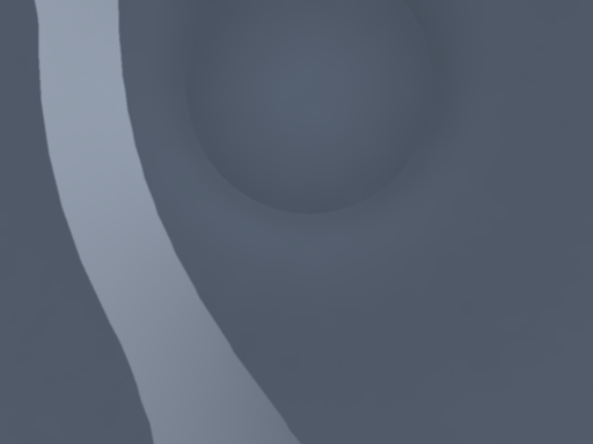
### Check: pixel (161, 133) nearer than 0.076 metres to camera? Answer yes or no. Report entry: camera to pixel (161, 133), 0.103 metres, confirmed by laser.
No.

